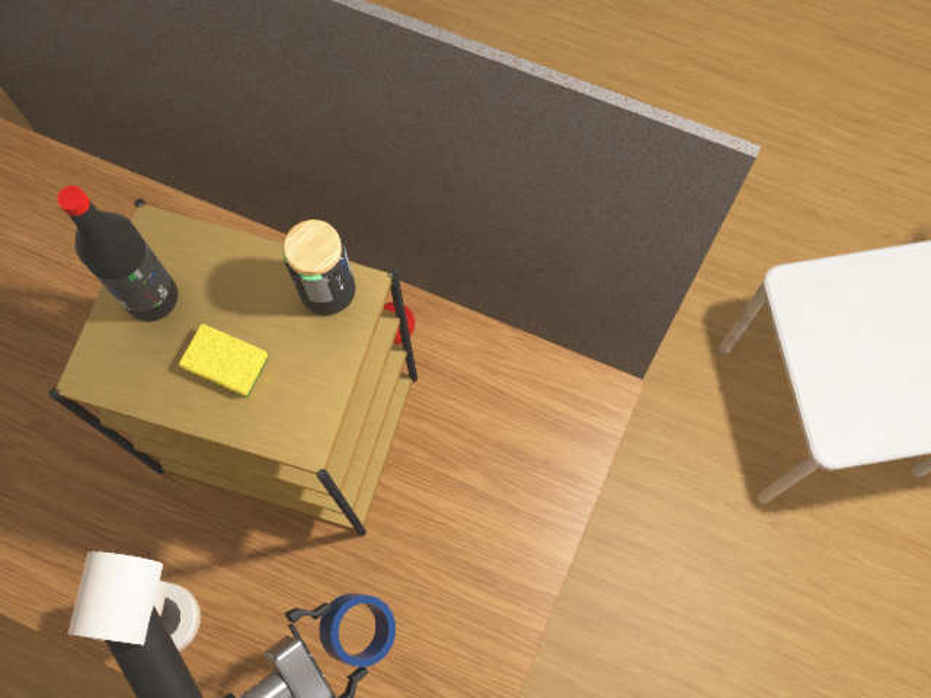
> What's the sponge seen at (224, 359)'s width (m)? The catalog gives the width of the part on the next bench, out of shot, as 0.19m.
In reality, the sponge seen at (224, 359) is 0.07m wide.
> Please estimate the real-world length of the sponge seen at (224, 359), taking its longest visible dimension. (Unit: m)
Along its longest axis, the sponge seen at (224, 359) measures 0.1m.
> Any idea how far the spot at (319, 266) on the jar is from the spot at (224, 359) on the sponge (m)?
The distance from the spot at (319, 266) on the jar to the spot at (224, 359) on the sponge is 0.21m.
